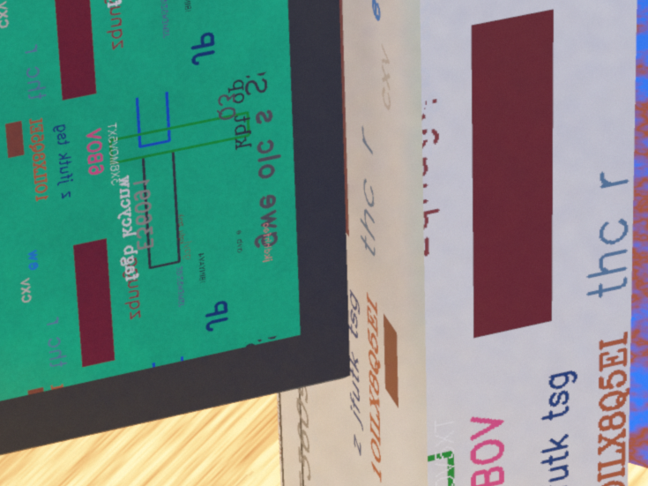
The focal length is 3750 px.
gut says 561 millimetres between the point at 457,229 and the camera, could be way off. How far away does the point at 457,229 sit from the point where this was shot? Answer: I'd estimate 626 millimetres.
